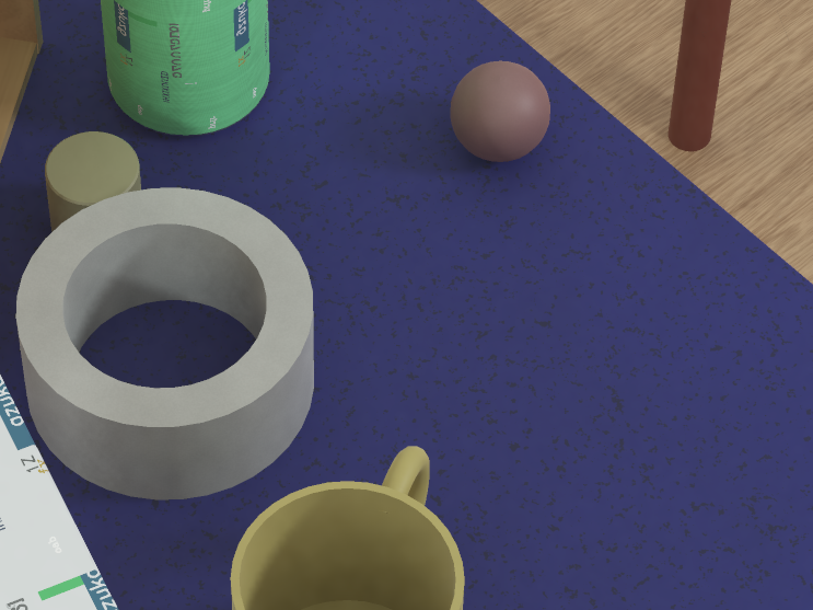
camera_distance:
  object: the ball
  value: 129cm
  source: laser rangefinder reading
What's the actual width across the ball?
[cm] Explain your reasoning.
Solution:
Distance ≈ 129.0 cm (from the question)
Opposite edges: (465, 146), (535, 76)
Size in pixels = √((535 − 465)² + (146 − 76)²) = 99 px
Focal length ≈ 3280 px
Actual size = distance × size in pixels / focal length = 129.0 × 99 / 3280 = 3.9 cm
